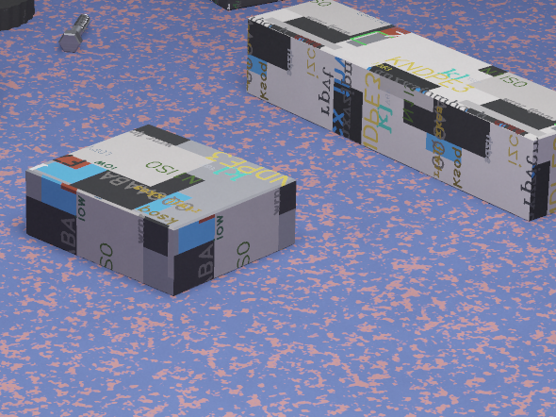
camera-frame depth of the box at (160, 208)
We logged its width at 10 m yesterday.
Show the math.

10 m can't be right, so I'll go by the picture.
Actual span ≈ 10.0 cm
Opposite edges: (40, 164), (274, 252)
Span in pixels = √((274 - 40)² + (252 - 164)²) = 250 px
Focal length ≈ 2920 px
Distance from the camera = focal length × actual span / span in pixels = 2920 × 10.0 / 250 = 116.8 cm
